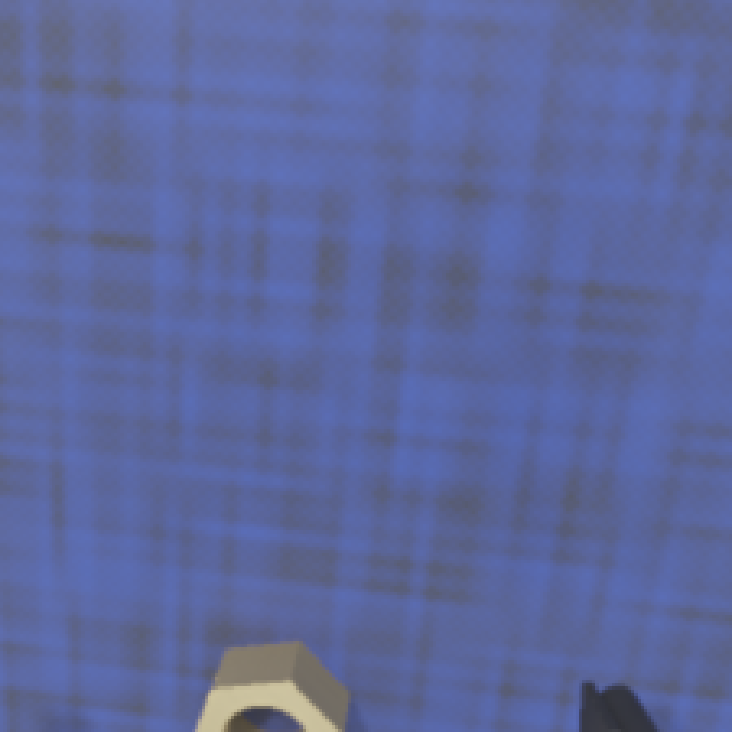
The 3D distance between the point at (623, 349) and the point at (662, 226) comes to 0.02 m.
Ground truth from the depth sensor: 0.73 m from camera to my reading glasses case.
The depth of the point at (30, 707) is 0.22 m.
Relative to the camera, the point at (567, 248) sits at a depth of 0.18 m.
